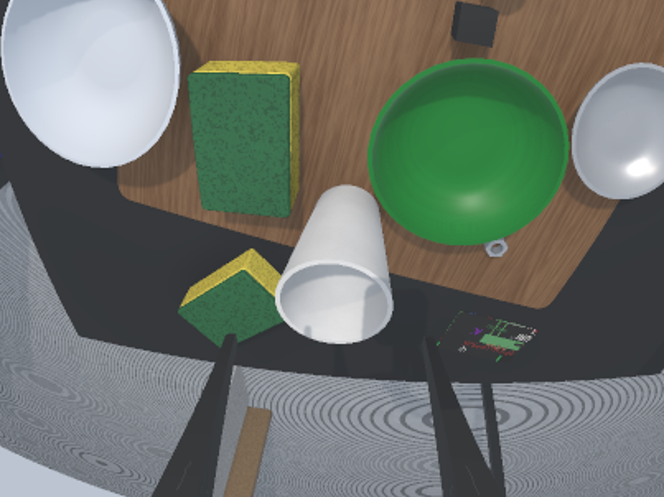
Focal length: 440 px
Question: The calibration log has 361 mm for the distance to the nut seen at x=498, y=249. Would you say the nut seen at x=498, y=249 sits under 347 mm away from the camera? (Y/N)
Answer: N.

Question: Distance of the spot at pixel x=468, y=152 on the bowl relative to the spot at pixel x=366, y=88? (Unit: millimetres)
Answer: 90 mm.

